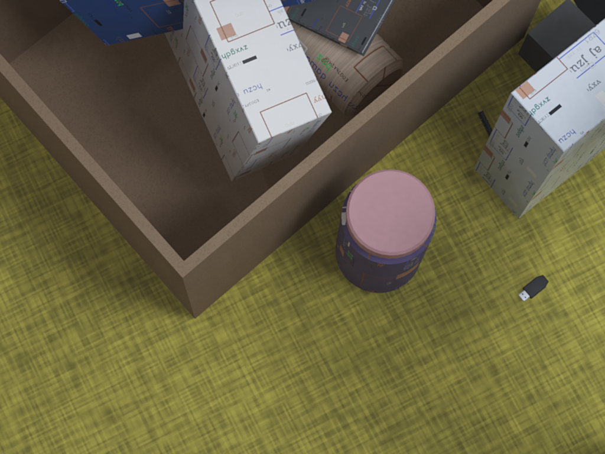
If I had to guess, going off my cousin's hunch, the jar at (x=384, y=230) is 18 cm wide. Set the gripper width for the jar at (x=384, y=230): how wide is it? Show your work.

Distance from the camera ≈ 110.0 cm
Opposite edges: (340, 218), (429, 244)
Size in the image = √((429 - 340)² + (244 - 218)²) = 93 px
Focal length ≈ 1380 px
Actual size = distance from the camera · size in the image / focal length = 110.0 · 93 / 1380 = 7.4 cm
